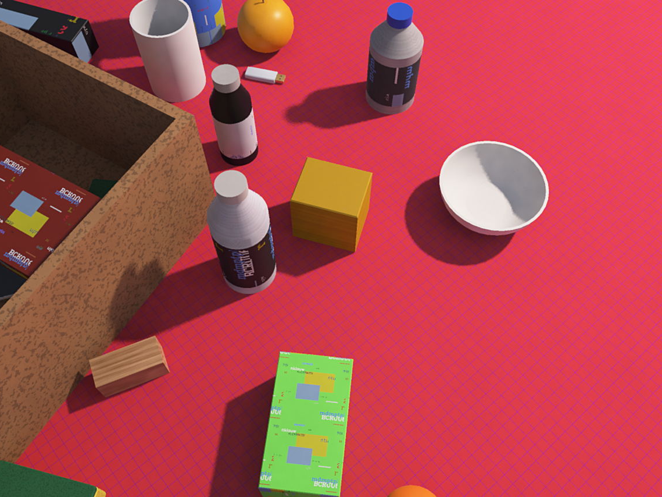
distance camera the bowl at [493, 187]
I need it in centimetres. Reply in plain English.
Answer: About 79.9 centimetres.
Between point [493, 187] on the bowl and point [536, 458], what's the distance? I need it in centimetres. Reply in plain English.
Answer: It's about 32.2 centimetres.
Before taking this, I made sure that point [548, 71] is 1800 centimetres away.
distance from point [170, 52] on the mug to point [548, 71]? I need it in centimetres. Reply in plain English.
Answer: Roughly 51 centimetres.
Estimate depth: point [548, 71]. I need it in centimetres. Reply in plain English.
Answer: Roughly 90.1 centimetres. The 1800 centimetres figure must have the wrong number or unit.
